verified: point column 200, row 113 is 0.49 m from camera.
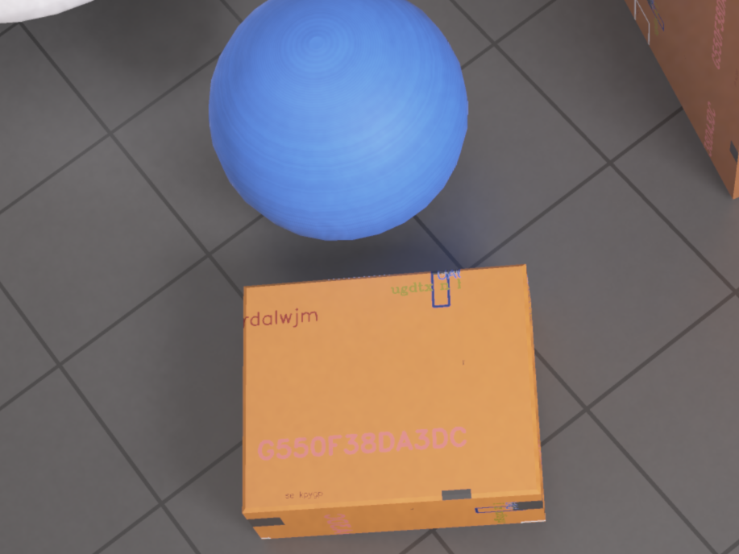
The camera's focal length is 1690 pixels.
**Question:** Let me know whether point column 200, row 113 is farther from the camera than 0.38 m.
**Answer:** Yes.

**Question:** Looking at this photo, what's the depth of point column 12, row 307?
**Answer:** ~0.47 m.

